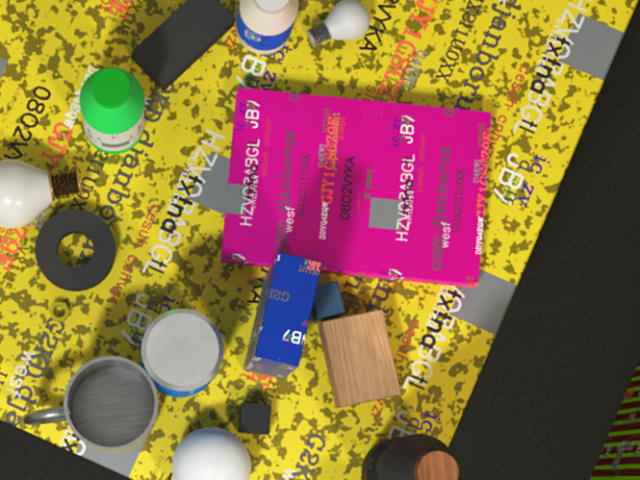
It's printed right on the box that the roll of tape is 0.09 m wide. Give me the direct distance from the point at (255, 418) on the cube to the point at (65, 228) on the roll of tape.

0.3 m

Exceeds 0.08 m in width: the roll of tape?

Yes

